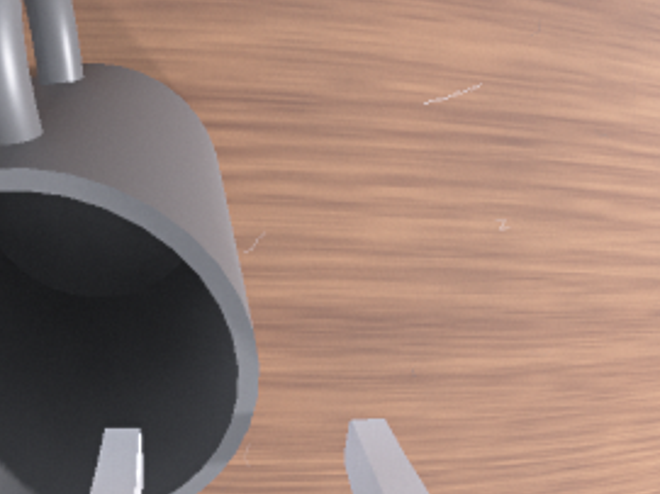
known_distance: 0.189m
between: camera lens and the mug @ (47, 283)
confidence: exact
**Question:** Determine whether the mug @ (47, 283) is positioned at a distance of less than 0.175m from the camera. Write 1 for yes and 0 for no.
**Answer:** 0

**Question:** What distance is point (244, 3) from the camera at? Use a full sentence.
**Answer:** The camera is separated from point (244, 3) by 0.173m.

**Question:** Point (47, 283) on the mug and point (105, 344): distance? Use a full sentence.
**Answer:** The direct distance between point (47, 283) on the mug and point (105, 344) works out to 0.034m.

